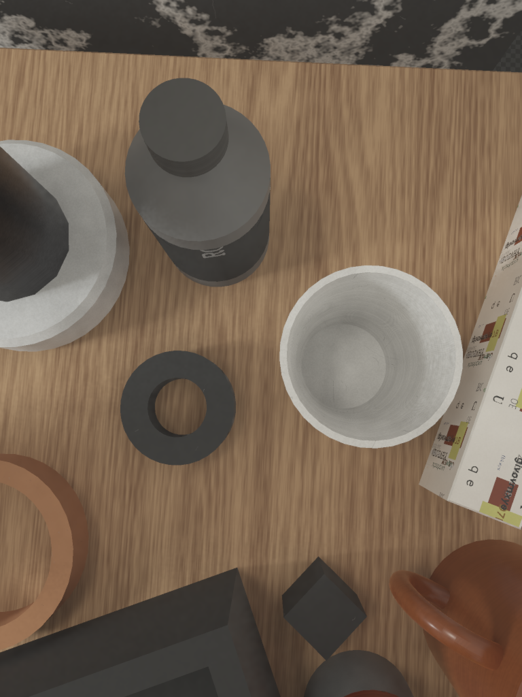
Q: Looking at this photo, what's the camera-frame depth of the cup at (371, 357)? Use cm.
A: Around 30.2 cm.
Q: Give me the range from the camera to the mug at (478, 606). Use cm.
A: Around 23.8 cm.
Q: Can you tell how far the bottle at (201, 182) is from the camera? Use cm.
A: Around 19.8 cm.
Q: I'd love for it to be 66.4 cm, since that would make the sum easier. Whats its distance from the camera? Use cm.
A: Around 19.8 cm.
